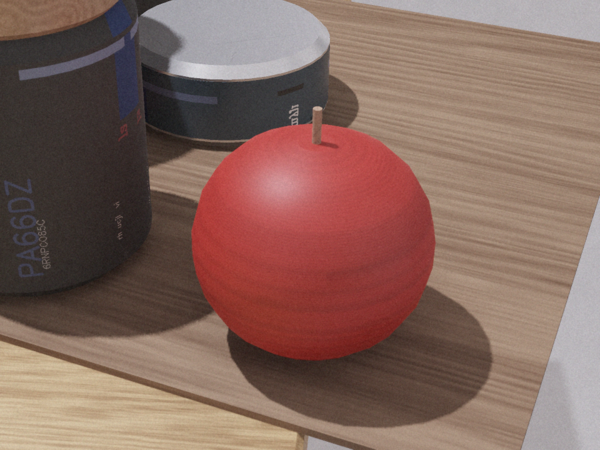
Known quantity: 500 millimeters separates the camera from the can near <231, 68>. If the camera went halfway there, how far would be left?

250 millimeters

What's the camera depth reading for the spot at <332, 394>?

370 millimeters

